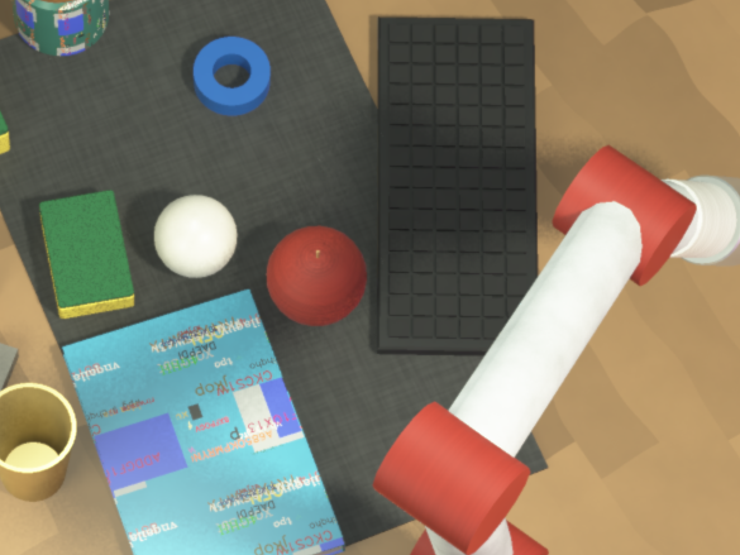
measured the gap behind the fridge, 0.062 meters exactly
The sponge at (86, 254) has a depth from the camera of 3.14 meters.
